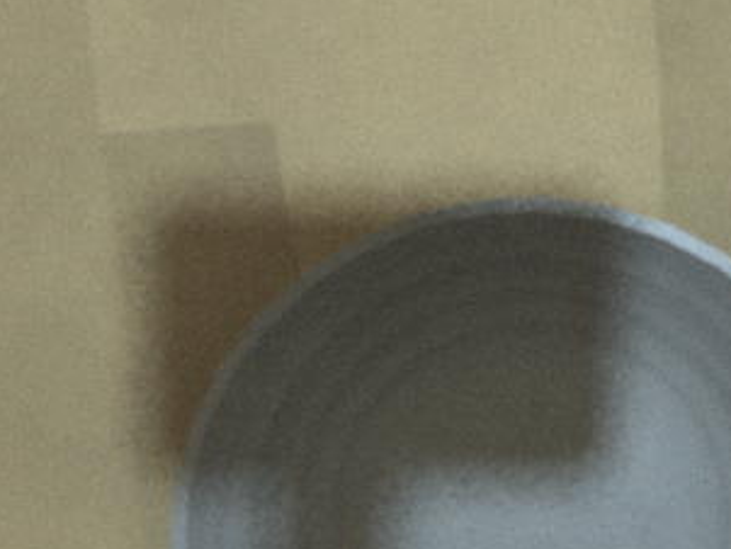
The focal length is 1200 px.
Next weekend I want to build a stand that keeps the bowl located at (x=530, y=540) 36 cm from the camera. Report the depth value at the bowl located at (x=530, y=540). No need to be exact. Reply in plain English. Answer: The bowl located at (x=530, y=540) has a depth from the camera of 27 cm.
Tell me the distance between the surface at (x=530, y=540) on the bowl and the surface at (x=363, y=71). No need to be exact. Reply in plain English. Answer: The Euclidean distance from the surface at (x=530, y=540) on the bowl to the surface at (x=363, y=71) measures 11 cm.
